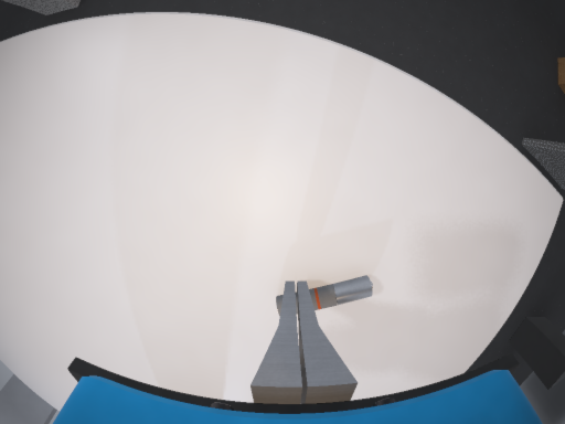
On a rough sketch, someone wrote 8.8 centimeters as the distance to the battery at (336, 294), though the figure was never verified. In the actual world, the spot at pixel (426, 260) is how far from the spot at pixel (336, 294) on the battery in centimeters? 5.2 centimeters.
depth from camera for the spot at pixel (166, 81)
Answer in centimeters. 8.3 centimeters.
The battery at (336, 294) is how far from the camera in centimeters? 10.1 centimeters.
